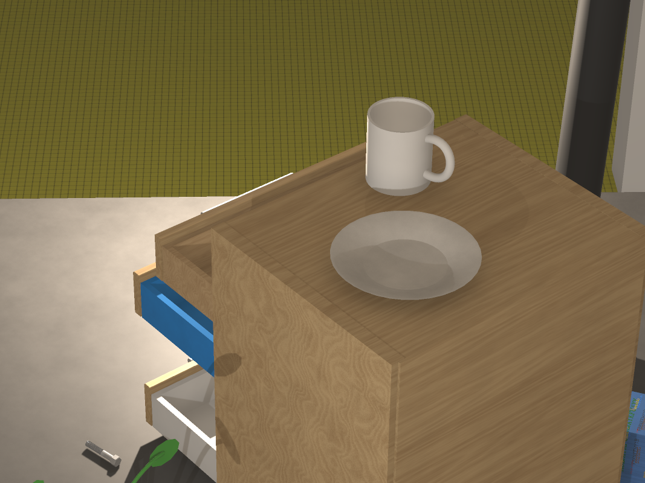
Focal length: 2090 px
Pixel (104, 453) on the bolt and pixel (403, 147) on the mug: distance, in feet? ~2 ft
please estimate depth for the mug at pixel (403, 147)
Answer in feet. ~7.6 ft
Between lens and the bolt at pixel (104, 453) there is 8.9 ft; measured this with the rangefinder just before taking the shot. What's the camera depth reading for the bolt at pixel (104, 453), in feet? 8.9 ft
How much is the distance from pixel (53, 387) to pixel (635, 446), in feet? ~2.6 ft
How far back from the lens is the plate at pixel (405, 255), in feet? ~7.6 ft
